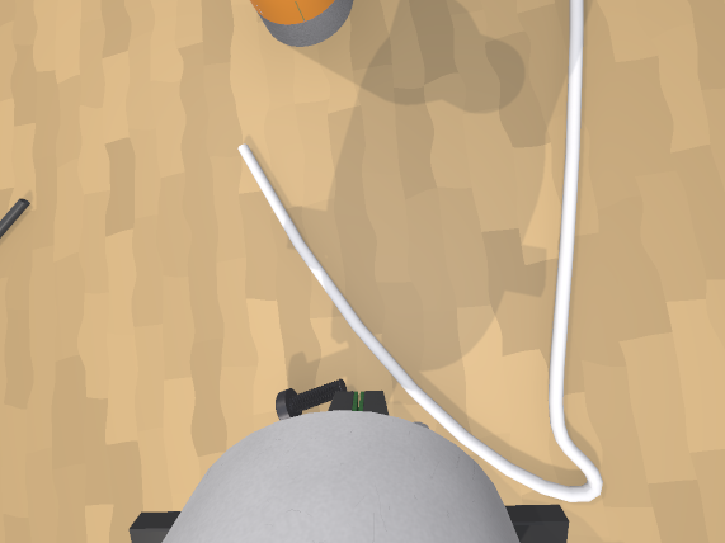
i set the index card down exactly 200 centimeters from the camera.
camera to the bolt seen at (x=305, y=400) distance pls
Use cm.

15.5 centimeters

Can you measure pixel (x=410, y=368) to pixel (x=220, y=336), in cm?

9.8 centimeters

